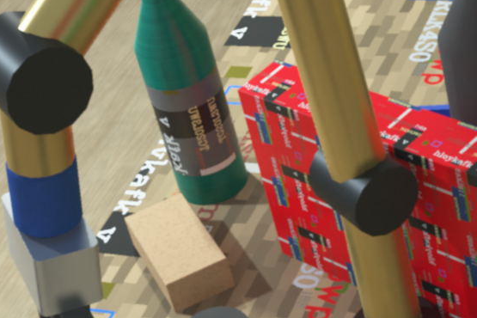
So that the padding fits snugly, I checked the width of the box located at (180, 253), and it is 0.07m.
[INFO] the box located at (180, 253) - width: 0.07m
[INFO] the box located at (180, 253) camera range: 1.5m
